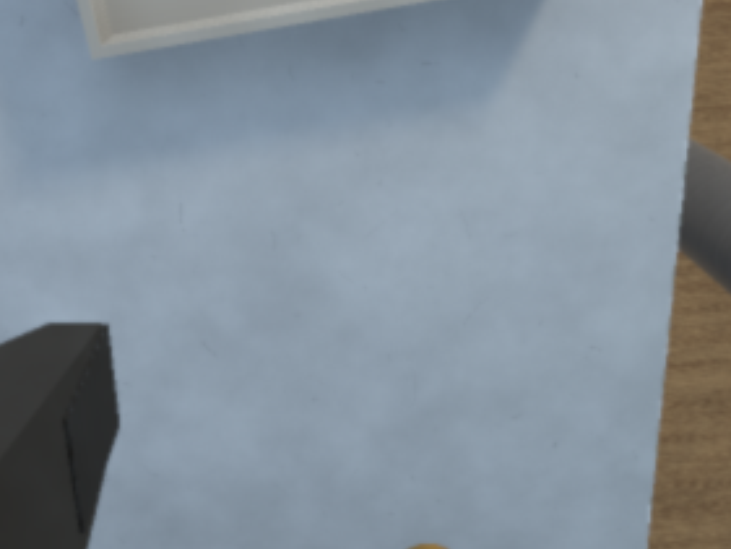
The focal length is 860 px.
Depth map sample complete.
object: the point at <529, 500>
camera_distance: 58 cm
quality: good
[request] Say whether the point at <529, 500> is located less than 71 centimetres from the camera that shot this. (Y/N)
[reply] Y
